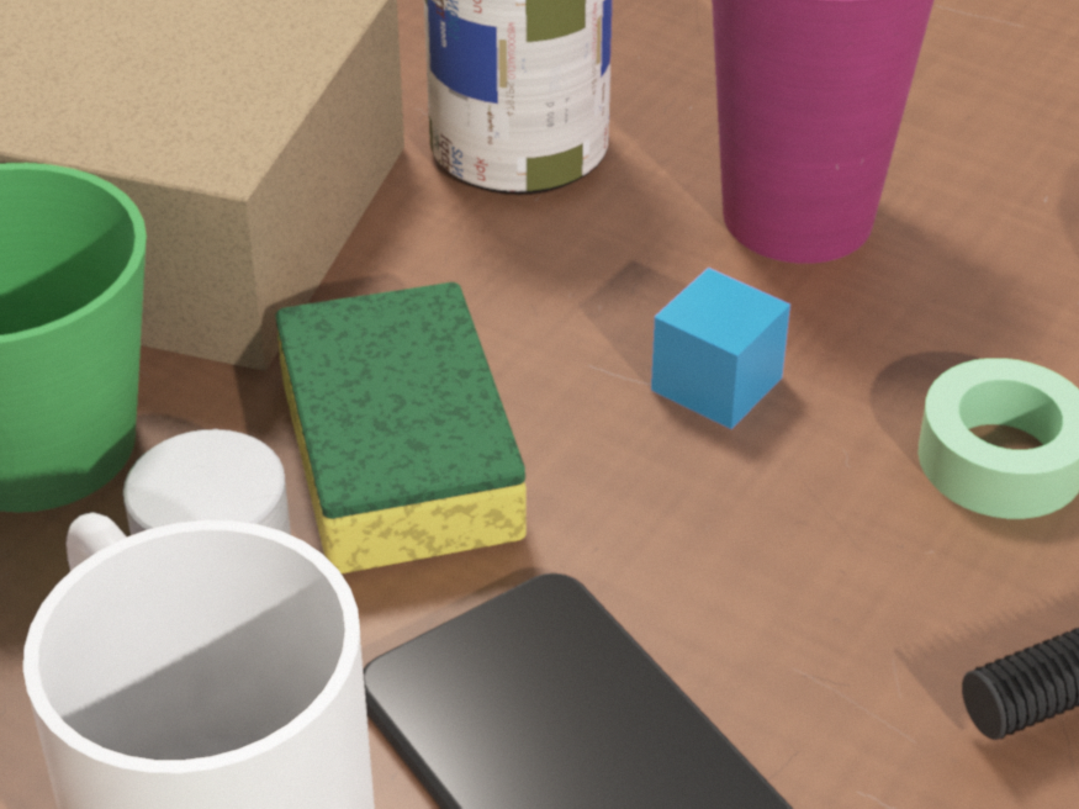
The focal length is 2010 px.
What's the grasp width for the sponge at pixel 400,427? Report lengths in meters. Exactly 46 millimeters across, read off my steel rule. 0.046 metres wide.
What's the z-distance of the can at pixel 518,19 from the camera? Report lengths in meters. It's 0.508 metres away.
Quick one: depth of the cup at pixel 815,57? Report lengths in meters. The depth is 0.479 metres.
